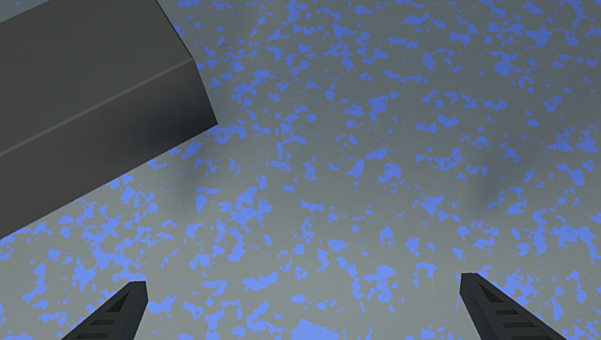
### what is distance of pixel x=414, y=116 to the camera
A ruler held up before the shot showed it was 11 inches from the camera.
11 inches.

